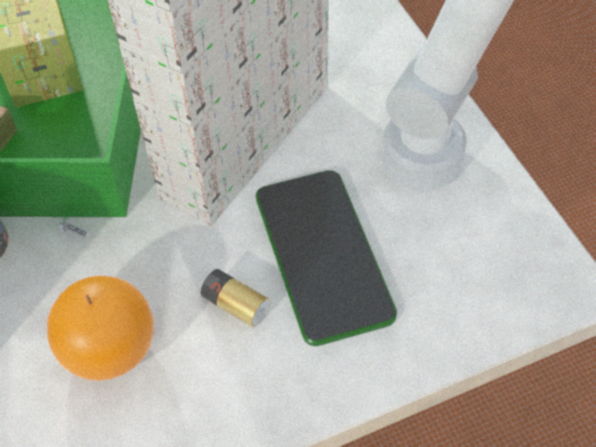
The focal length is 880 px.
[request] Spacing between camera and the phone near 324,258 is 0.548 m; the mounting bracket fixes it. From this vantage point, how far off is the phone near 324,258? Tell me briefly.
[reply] The camera sees the phone near 324,258 at a depth of 0.548 m.
